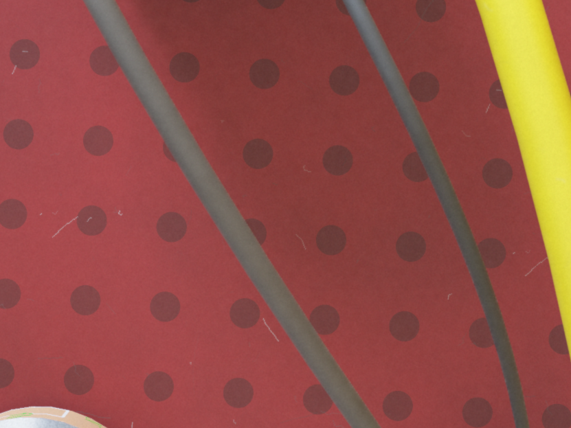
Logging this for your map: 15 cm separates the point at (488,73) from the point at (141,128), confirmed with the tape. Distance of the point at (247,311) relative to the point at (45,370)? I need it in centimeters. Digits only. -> 9
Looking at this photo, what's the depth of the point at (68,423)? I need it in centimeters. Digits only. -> 67
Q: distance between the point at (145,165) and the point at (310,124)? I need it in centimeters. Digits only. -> 7
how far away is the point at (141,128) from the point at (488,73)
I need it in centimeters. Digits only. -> 15
